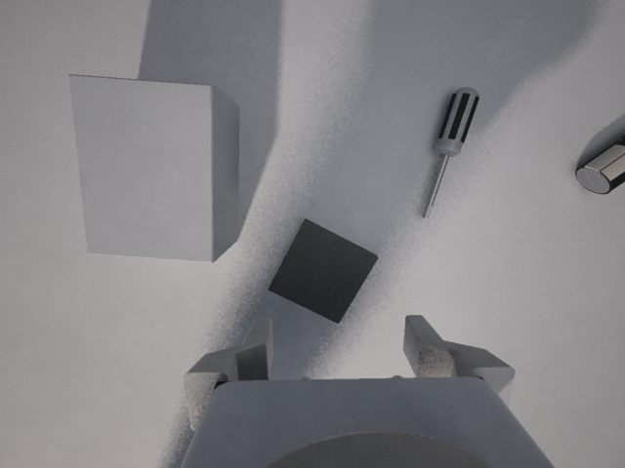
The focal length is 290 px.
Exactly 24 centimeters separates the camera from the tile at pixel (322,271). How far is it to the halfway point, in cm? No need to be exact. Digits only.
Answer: 12
